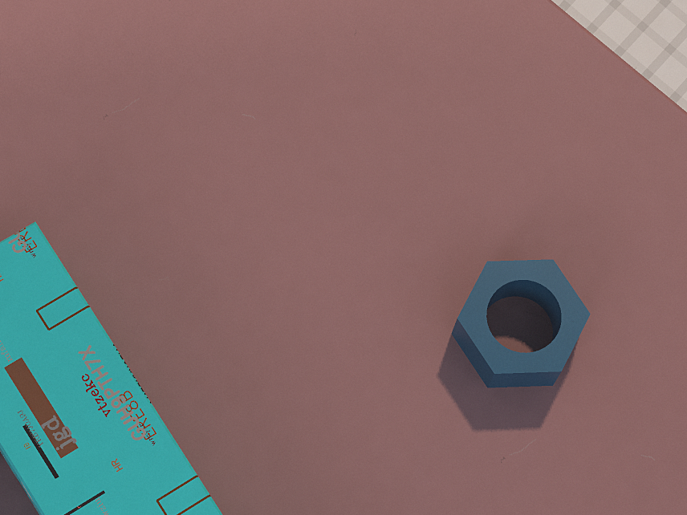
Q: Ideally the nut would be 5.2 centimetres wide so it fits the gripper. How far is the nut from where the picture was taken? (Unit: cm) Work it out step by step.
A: Physical span ≈ 3.8 cm
Endpoints: (468, 297), (571, 349)
Span in pixels = √((571 - 468)² + (349 - 297)²) = 115 px
Focal length ≈ 2180 px
Distance = focal length × physical span / span in pixels = 2180 × 3.8 / 115 = 72.0 cm
